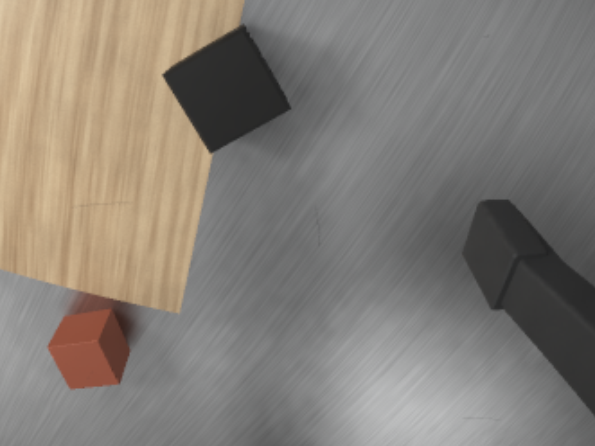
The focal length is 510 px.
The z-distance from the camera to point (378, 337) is 0.256 metres.
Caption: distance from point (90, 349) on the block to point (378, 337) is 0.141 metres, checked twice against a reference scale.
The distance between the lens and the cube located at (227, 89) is 0.165 metres.
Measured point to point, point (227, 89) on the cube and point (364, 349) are 0.157 metres apart.
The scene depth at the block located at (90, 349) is 0.212 metres.
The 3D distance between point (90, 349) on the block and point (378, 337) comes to 0.141 metres.
